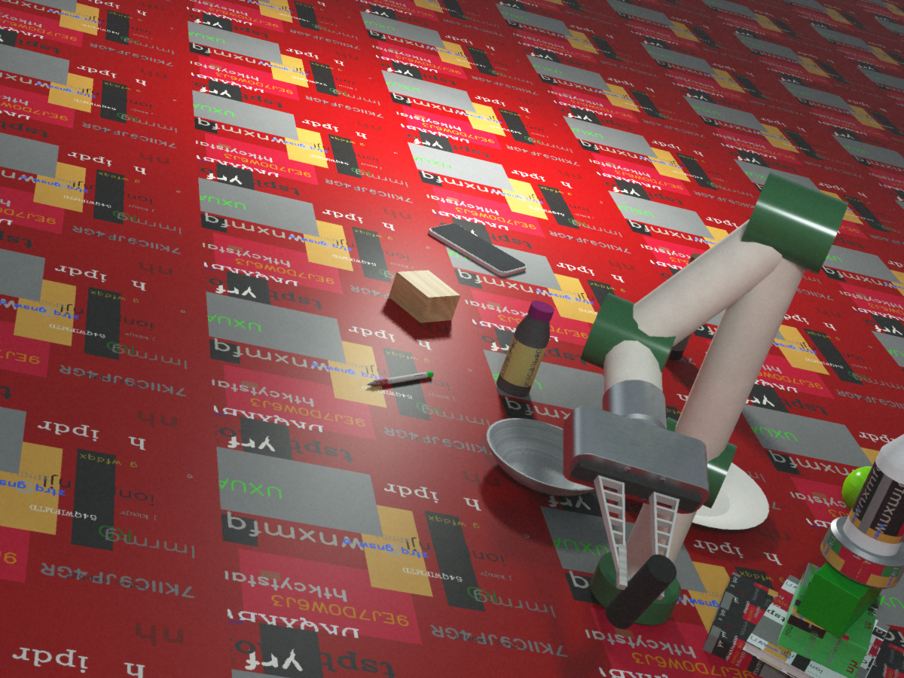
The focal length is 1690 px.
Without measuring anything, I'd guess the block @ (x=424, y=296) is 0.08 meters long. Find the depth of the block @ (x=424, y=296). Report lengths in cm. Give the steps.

Physical span: about 9.5 cm
Opposite edges: (396, 274), (452, 318)
Apparent span = sqrt((452 - 396)^2 + (318 - 274)^2) = 71 px
Depth = focal length * physical span / apparent span = 1690 * 9.5 / 71 = 226.1 cm
